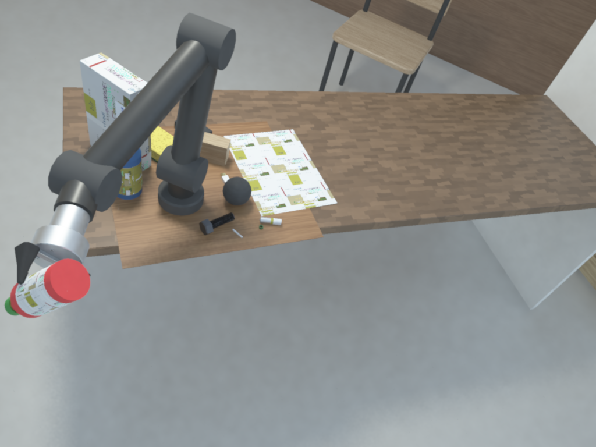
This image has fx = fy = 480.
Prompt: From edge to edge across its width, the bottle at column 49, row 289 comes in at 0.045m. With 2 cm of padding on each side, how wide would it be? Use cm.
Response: 8.5

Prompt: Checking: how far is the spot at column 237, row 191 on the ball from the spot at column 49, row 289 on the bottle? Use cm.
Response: 44.4

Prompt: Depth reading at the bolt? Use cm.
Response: 89

